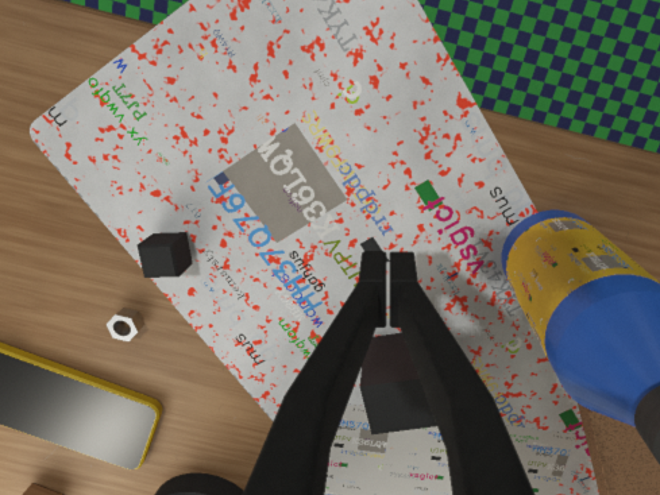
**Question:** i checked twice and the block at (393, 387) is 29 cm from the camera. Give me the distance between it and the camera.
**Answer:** The camera is 29 cm from the block at (393, 387).

